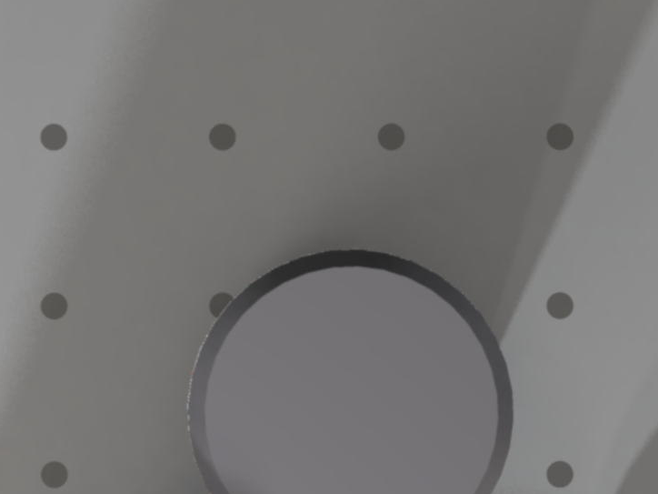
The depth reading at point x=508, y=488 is 52.9 centimeters.
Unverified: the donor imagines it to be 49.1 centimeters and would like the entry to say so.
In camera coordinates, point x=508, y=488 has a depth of 52.9 centimeters.
